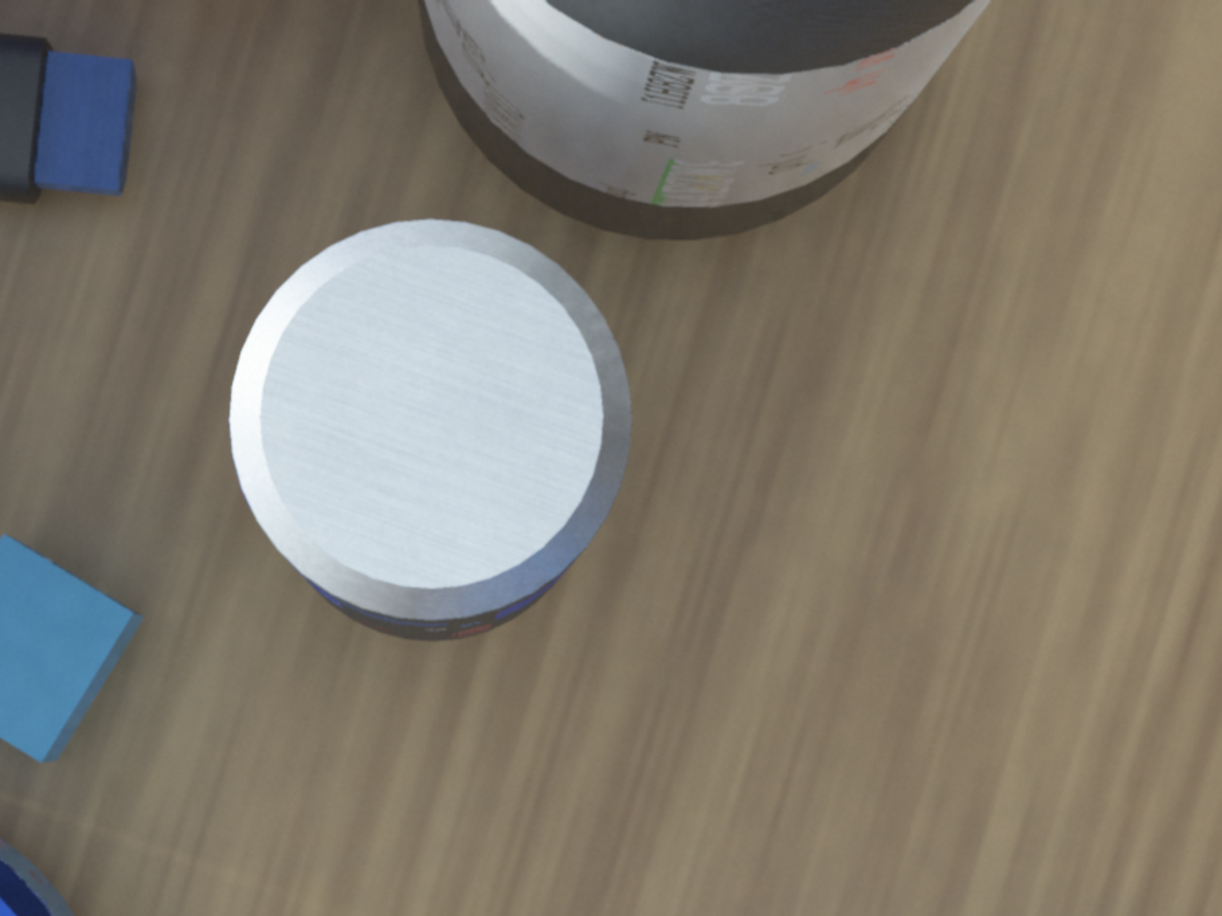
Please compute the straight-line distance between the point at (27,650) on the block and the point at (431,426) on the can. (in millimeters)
I get 132 millimetres.
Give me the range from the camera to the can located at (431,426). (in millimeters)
Maybe 465 millimetres.
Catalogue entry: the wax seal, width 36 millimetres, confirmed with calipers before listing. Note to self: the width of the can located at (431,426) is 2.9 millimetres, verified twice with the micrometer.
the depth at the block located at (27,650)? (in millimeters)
Its depth is about 575 millimetres.
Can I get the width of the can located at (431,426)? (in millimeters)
It looks closer to 53 millimetres, so I'd double-check that 2.9 millimetres.
